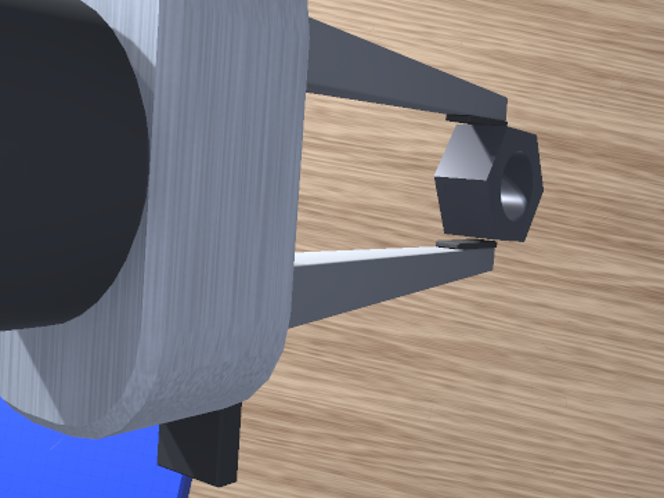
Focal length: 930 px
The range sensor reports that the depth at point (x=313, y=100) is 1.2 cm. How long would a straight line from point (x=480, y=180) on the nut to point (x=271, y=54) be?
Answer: Looks like 0.114 meters.
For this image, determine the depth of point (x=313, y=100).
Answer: 1.2 cm can't be right. It looks like about 1.197 meters.
